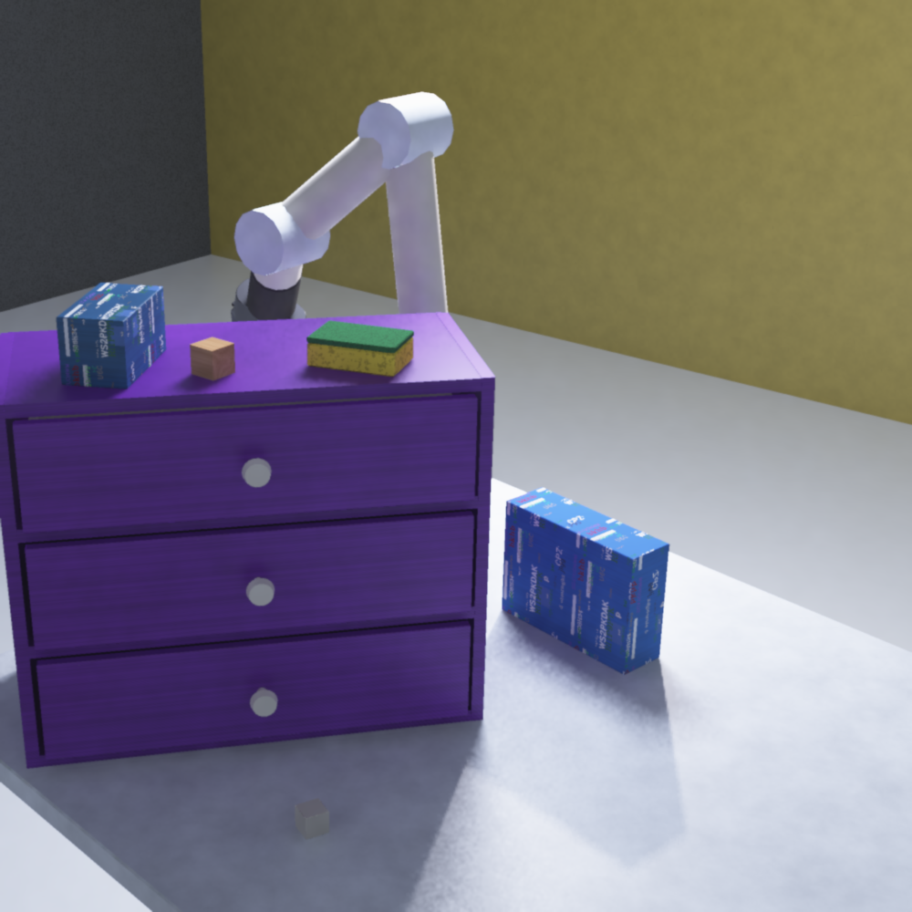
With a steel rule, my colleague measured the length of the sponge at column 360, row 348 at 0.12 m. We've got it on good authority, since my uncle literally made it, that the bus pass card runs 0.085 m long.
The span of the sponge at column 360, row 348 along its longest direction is 0.12 m.
